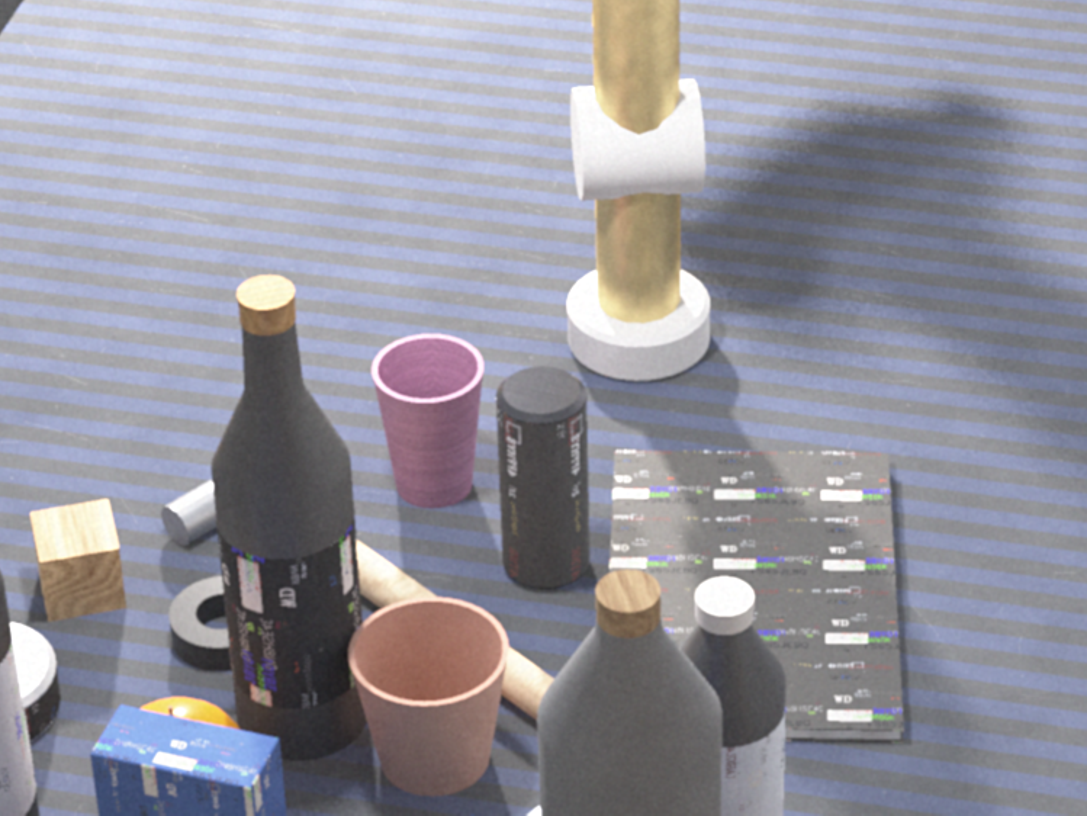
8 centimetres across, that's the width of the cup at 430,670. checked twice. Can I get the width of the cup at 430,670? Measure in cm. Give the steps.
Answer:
Actual size = 8.0 cm (your figure)
There's nothing to calculate: the width is 8.0 cm.
